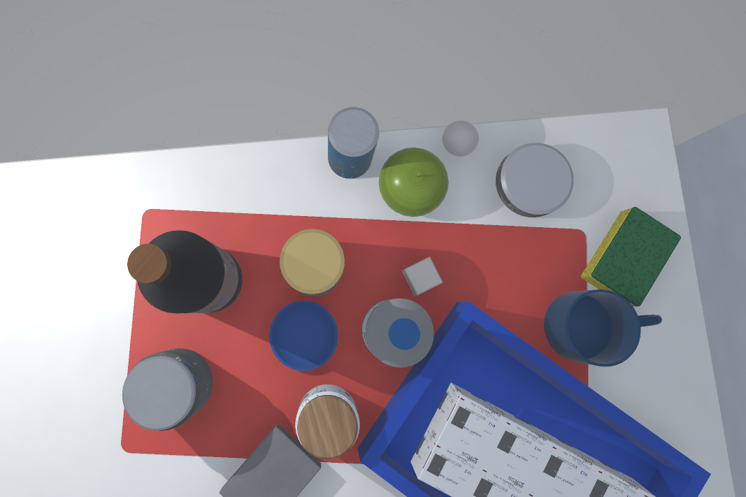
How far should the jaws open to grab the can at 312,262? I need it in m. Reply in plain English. It measures about 0.065 m.
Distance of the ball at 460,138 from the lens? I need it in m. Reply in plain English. Approximately 0.839 m.
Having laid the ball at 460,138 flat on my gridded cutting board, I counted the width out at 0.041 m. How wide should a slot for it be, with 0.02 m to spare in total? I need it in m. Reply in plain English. That would be 0.061 m.
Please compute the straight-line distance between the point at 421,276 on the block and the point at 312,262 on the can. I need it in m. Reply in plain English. I get 0.152 m.
